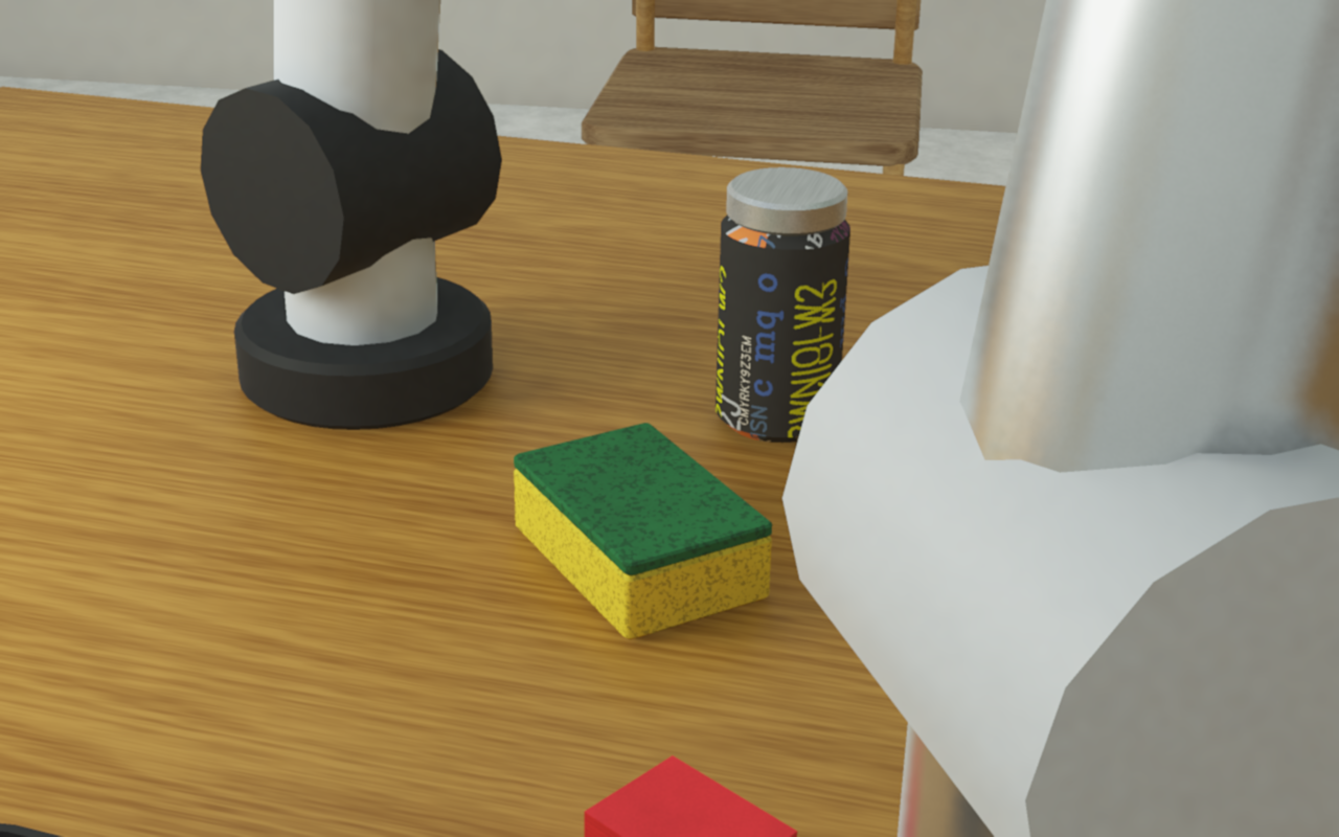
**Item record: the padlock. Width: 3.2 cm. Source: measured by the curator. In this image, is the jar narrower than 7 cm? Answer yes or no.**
Yes.

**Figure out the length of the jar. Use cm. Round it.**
Approximately 13 cm.

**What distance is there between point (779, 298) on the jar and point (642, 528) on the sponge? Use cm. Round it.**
Approximately 16 cm.

